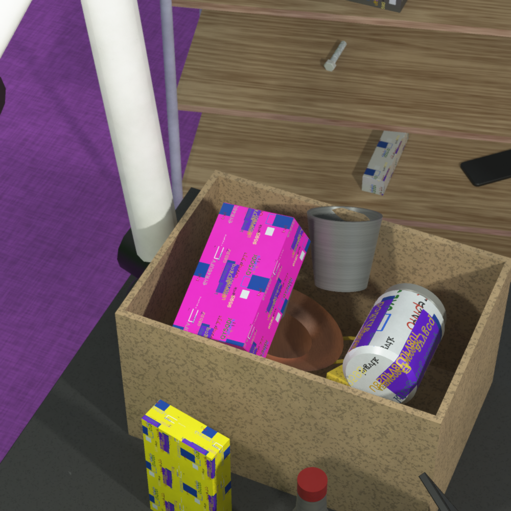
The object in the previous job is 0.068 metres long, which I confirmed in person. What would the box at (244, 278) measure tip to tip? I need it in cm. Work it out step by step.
Distance from the camera ≈ 155.6 cm
Edges: (218, 342), (269, 212)
Apparent size = √((269 - 218)² + (342 - 212)²) = 140 px
Focal length ≈ 1410 px
Real size = distance from the camera × apparent size / focal length = 155.6 × 140 / 1410 = 15.4 cm
